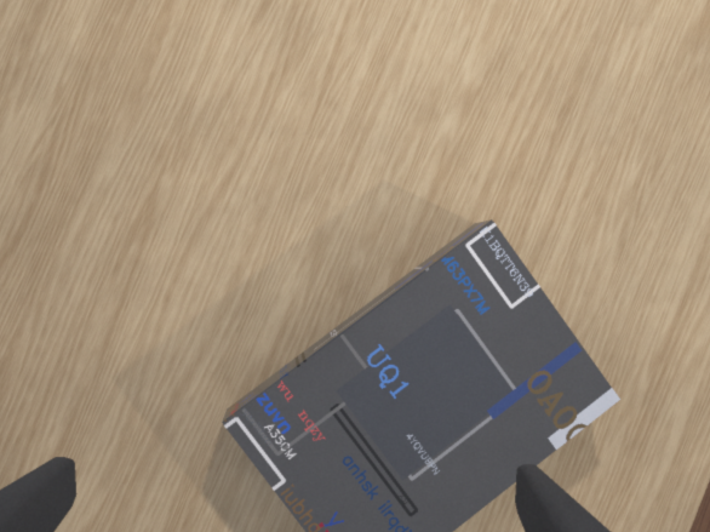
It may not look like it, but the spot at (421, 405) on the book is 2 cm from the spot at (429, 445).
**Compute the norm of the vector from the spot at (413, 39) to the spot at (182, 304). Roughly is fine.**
18 cm.

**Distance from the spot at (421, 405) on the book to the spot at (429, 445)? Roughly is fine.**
2 cm.

